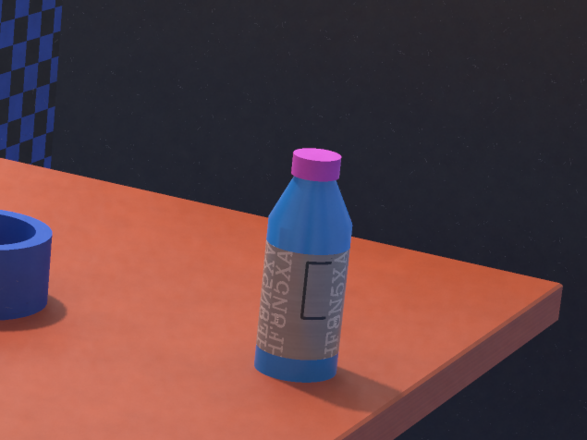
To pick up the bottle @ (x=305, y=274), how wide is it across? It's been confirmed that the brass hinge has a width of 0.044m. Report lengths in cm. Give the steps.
Depth ~ 162.4 cm
Endpoints: (264, 260), (347, 269)
Size in the image = sqrt((347 - 264)**2 + (269 - 260)**2) = 83 px
Focal length ~ 2610 px
True size = depth * size in the image / focal length = 162.4 * 83 / 2610 = 5.2 cm
